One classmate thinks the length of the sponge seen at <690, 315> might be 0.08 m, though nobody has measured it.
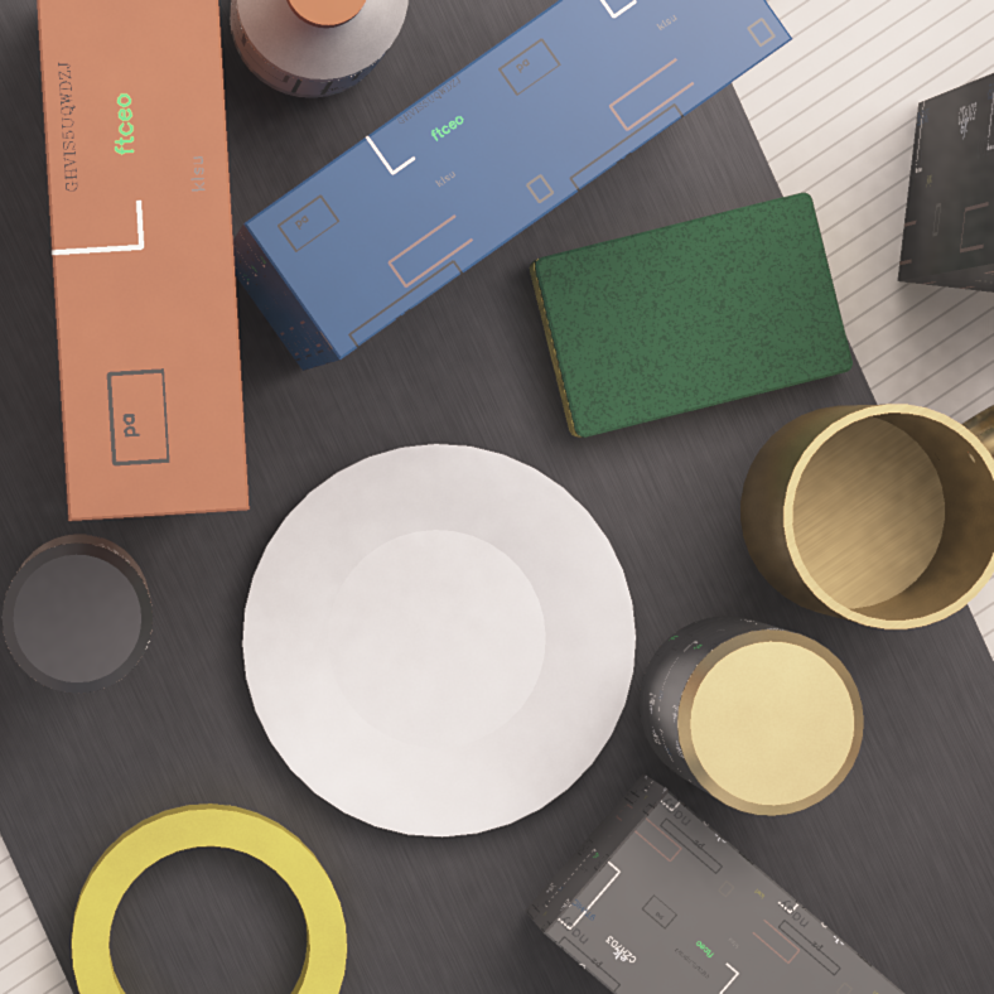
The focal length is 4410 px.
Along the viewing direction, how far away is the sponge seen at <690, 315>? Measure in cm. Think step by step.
Physical size: about 10.9 cm
Edges: (550, 350), (832, 280)
Apparent size = sqrt((832 - 550)^2 + (350 - 280)^2) = 291 px
Distance = focal length * physical size / apparent size = 4410 * 10.9 / 291 = 165.2 cm
